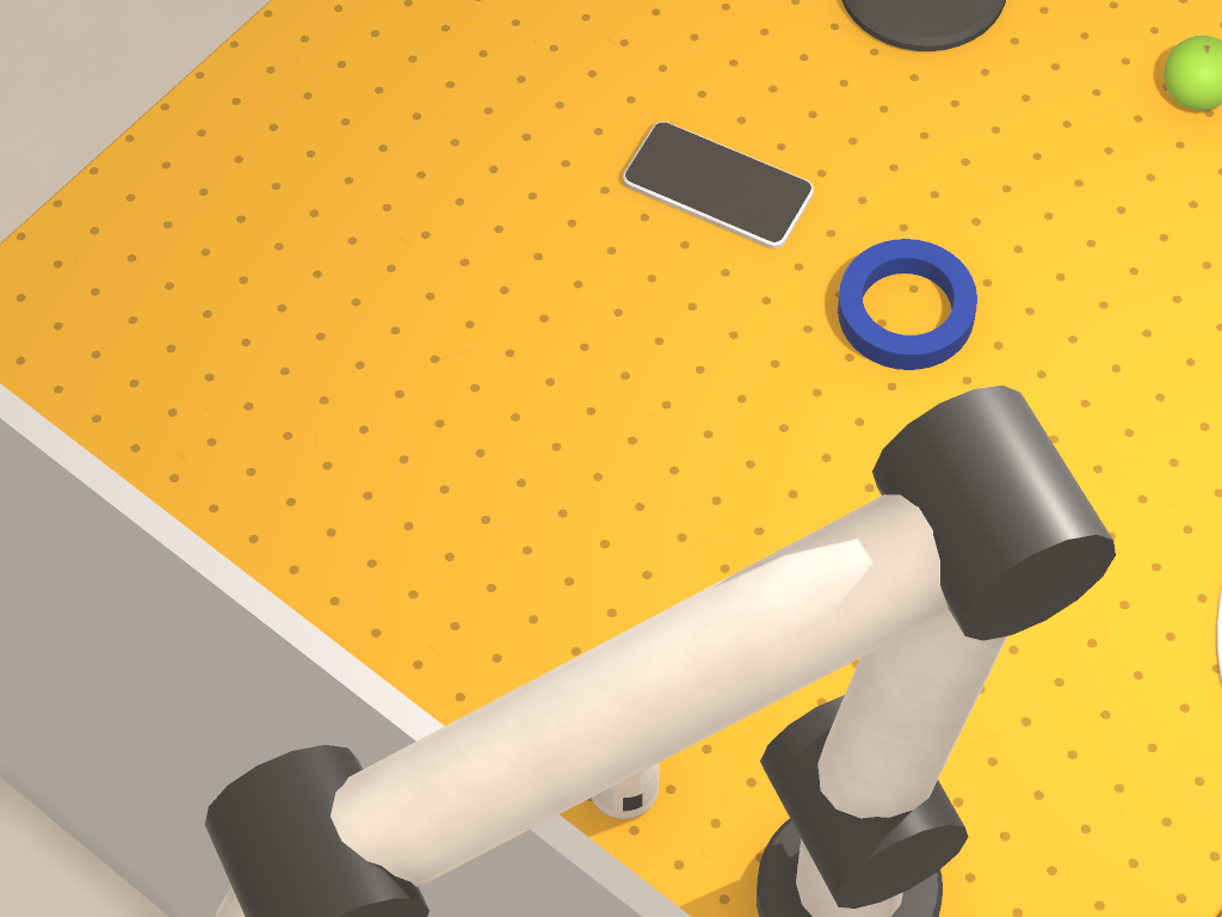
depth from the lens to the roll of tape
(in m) ~2.56 metres
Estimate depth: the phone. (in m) ~2.66 metres
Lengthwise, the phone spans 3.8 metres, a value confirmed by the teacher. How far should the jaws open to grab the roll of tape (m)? ~0.11 metres
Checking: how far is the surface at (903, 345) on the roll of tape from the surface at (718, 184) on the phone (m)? ~0.23 metres
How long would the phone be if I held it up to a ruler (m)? Roughly 0.15 metres. The 3.8 metres figure must have the wrong number or unit.
